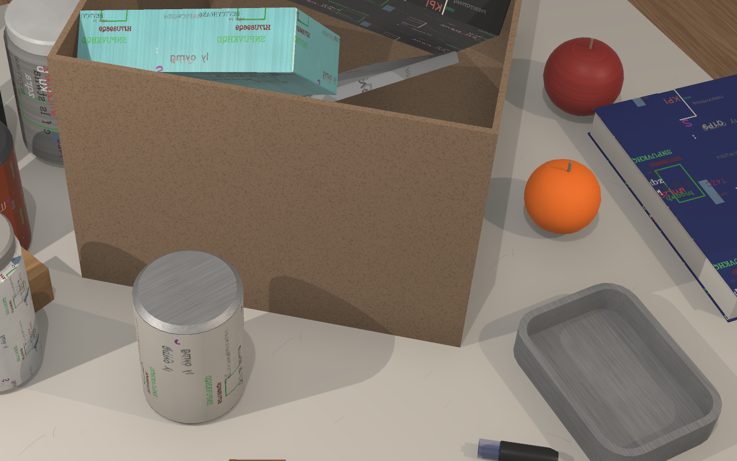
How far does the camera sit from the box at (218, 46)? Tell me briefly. The depth of the box at (218, 46) is 83.5 centimeters.
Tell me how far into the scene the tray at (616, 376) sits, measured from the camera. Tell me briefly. The tray at (616, 376) sits 95.4 centimeters from the camera.
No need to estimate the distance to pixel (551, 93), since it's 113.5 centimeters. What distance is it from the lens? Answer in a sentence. Relative to the camera, pixel (551, 93) sits at a depth of 113.5 centimeters.
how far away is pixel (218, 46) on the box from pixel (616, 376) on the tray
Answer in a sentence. The vector from pixel (616, 376) on the tray to pixel (218, 46) on the box has a length of 38.5 centimeters.
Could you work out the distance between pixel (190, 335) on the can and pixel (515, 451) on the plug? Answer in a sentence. The Euclidean distance from pixel (190, 335) on the can to pixel (515, 451) on the plug measures 24.4 centimeters.
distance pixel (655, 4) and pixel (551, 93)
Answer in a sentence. A straight line from pixel (655, 4) to pixel (551, 93) would be 179.8 centimeters long.
